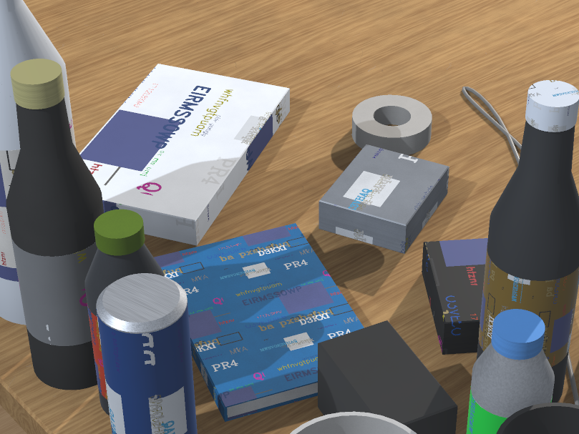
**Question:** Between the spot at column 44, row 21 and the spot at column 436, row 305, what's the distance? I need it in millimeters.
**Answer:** 567

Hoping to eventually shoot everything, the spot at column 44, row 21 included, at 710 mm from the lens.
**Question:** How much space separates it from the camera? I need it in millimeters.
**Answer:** 1363

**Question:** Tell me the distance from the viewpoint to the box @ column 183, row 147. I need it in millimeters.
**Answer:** 1140

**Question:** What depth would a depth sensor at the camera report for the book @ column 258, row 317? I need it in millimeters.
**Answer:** 987

